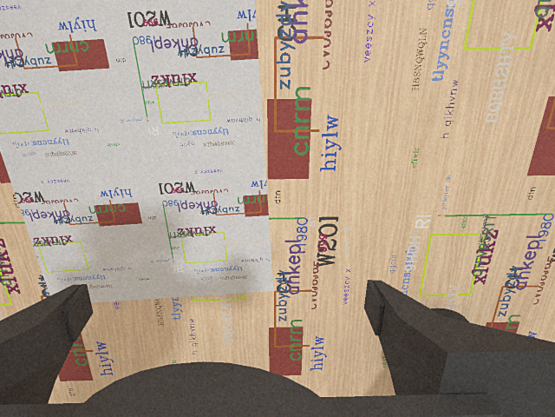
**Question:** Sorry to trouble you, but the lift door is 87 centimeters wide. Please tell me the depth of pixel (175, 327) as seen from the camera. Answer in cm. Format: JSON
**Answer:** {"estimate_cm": 37.1}

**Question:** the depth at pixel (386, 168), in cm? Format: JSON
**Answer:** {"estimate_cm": 31.7}

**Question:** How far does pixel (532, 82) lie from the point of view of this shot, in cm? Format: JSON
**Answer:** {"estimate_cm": 29.5}

